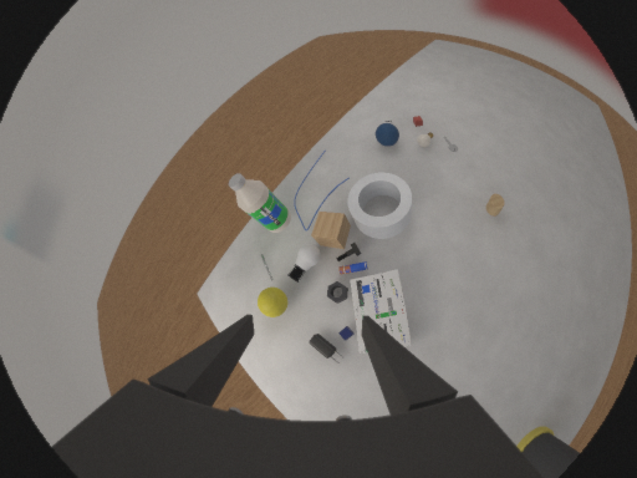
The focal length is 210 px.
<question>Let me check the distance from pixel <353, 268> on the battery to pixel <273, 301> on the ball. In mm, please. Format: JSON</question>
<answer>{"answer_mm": 150}</answer>
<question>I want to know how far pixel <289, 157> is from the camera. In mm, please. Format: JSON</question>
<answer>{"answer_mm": 1757}</answer>
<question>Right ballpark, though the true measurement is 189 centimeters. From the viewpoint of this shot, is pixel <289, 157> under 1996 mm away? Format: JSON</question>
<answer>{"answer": true}</answer>
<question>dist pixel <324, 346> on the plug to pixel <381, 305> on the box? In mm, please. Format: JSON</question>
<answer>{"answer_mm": 124}</answer>
